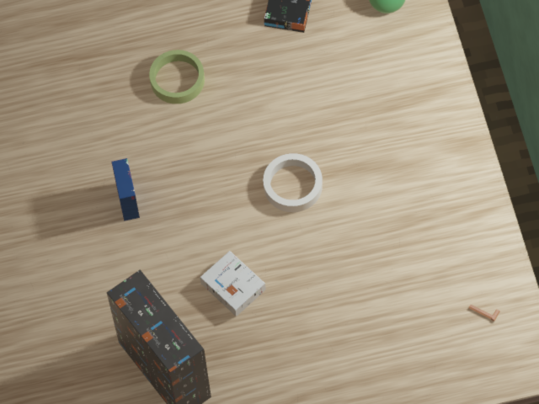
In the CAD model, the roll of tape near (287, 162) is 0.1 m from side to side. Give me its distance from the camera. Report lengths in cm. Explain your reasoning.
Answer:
True size = 10.0 cm (your figure)
Endpoints: (264, 182), (322, 182)
Apparent size = 322 - 264 = 58 px
Focal length: about 2090 px
Distance = focal length * true size / apparent size = 2090 * 10.0 / 58 = 360.3 cm
